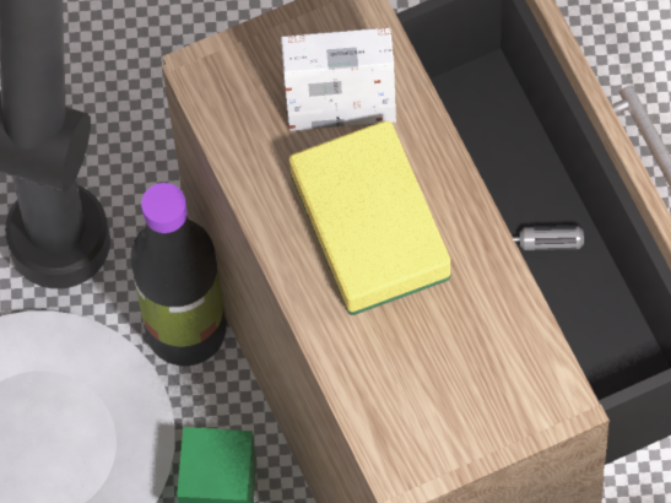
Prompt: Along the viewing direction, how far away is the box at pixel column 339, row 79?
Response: Roughly 2.55m.

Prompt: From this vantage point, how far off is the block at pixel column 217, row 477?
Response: Roughly 2.79m.

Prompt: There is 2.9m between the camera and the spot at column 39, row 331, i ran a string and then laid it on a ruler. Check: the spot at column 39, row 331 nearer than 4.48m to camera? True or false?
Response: True.

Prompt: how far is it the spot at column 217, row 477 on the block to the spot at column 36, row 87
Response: Roughly 0.32m.

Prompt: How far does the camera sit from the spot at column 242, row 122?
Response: Roughly 2.63m.

